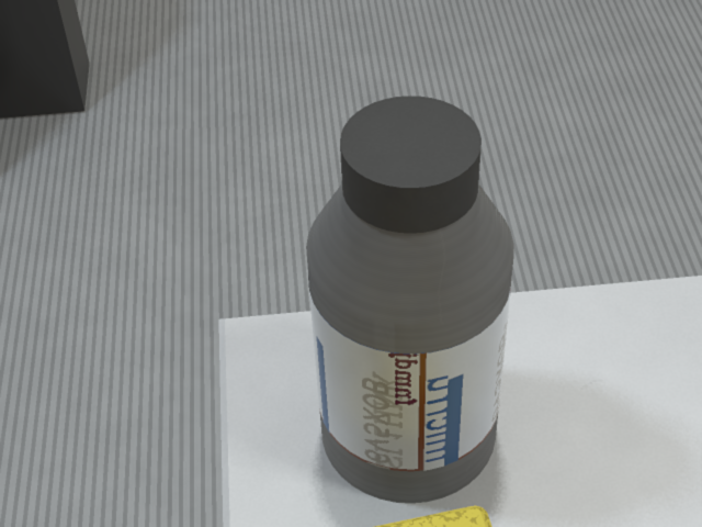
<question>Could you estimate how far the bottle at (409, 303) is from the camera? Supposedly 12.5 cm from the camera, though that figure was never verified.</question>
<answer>25.4 cm</answer>
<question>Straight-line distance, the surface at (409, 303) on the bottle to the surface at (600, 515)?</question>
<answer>9.1 cm</answer>
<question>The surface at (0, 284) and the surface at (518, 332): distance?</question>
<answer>112.1 cm</answer>
